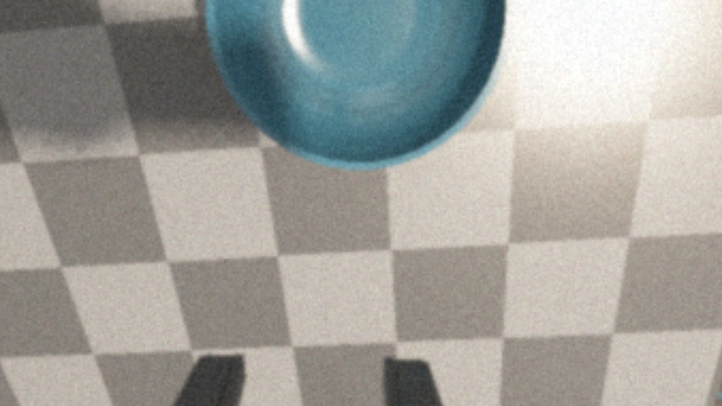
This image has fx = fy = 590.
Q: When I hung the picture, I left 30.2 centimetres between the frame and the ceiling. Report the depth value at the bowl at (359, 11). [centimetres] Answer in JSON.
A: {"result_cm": 23.6}
